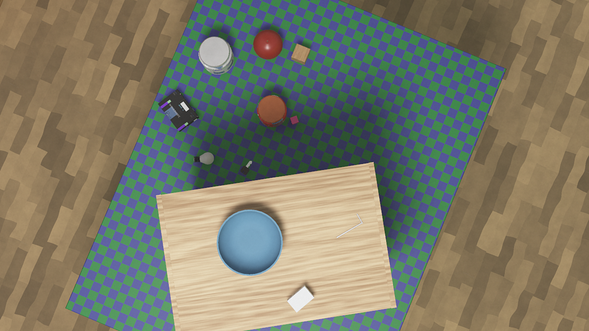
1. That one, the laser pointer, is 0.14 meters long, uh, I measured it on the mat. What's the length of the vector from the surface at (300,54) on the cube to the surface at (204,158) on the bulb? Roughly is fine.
0.4 meters.
